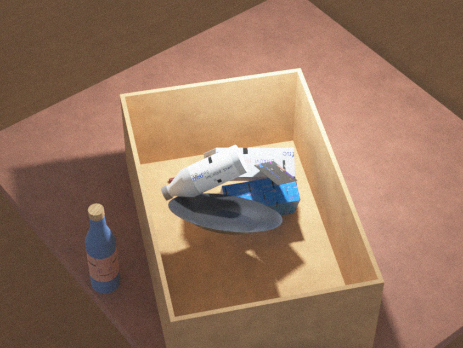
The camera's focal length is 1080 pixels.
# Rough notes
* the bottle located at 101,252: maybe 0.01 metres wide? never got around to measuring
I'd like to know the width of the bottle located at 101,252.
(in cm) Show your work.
Depth ≈ 214.1 cm
Endpoints: (86, 250), (116, 246)
Apparent size = √((116 − 86)² + (250 − 246)²) = 30 px
True size = depth × apparent size / focal length = 214.1 × 30 / 1080 = 5.9 cm
